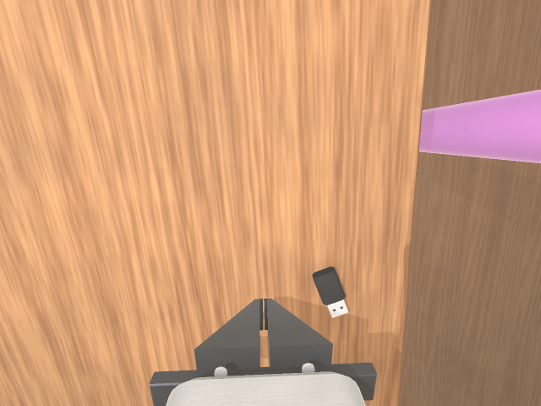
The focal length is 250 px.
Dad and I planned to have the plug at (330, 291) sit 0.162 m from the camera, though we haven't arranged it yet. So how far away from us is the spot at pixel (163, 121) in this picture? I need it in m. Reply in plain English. The range from the camera to the spot at pixel (163, 121) is 0.146 m.
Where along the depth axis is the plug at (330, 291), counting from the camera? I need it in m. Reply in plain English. The distance from the camera to the plug at (330, 291) is 0.167 m.
